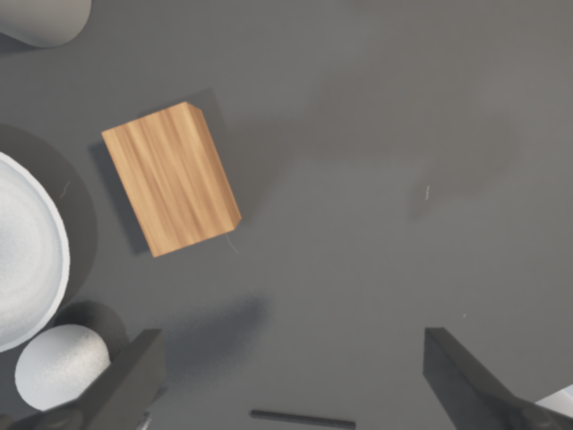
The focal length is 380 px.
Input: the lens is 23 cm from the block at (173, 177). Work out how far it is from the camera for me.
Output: 23 cm.
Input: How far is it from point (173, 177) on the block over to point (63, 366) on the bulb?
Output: 14.2 cm.
